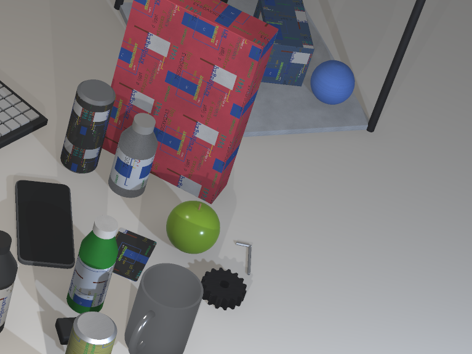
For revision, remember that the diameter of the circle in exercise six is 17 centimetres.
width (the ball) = 7 centimetres
